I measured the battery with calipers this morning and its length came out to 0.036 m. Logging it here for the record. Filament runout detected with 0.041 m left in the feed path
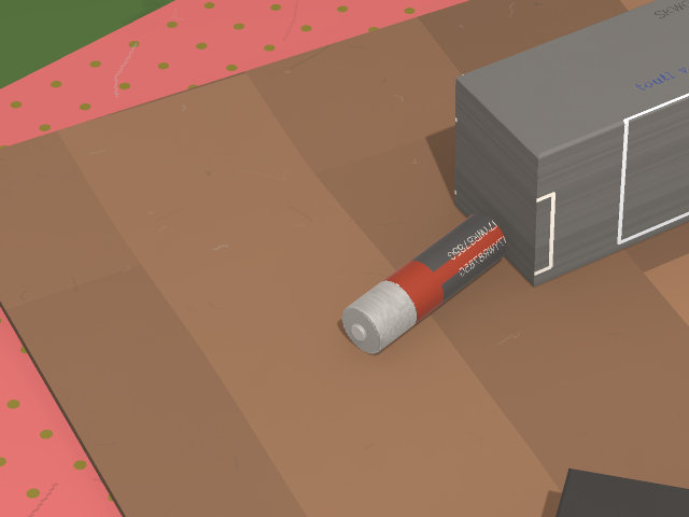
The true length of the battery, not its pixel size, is 0.036 m.
